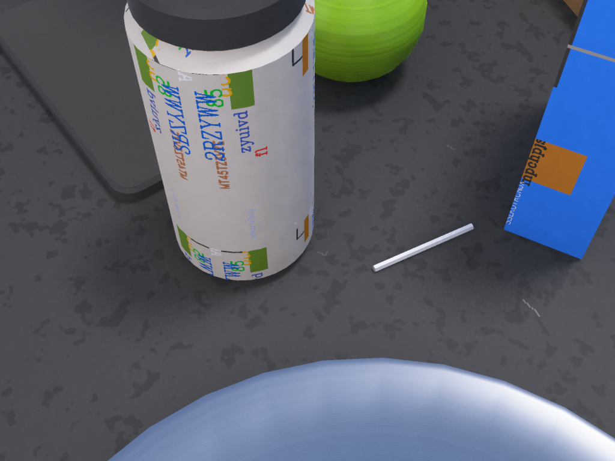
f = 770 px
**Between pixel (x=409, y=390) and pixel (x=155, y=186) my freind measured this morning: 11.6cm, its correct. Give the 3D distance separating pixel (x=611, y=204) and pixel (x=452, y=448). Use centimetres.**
The straight-line distance between pixel (x=611, y=204) and pixel (x=452, y=448) is 11.4cm.

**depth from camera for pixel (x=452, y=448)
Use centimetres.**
Relative to the camera, pixel (x=452, y=448) sits at a depth of 20.9cm.

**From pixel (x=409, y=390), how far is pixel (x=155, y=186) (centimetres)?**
In the real scene, pixel (x=409, y=390) and pixel (x=155, y=186) are separated by 11.6cm, point to point.

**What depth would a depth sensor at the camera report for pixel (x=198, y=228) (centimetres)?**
The camera sees pixel (x=198, y=228) at a depth of 22.9cm.

